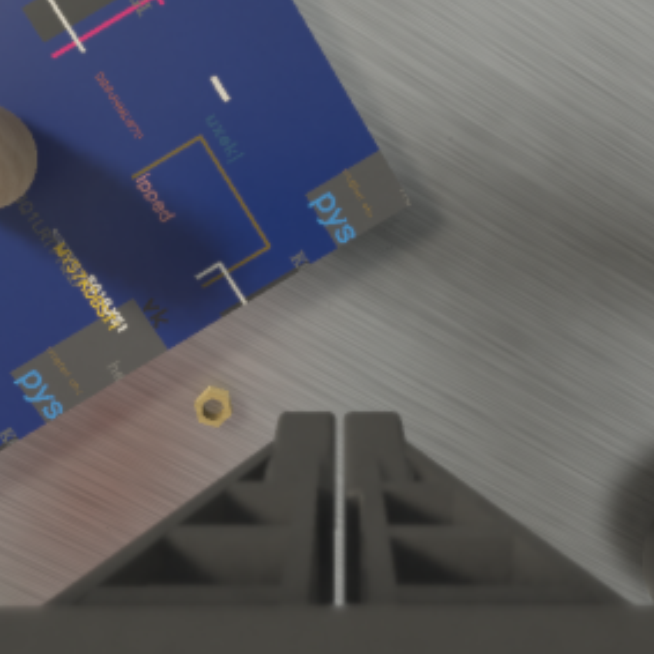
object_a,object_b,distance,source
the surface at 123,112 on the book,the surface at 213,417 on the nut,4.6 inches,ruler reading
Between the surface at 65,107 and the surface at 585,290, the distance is 7.9 inches.
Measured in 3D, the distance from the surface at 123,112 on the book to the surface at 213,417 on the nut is 4.6 inches.
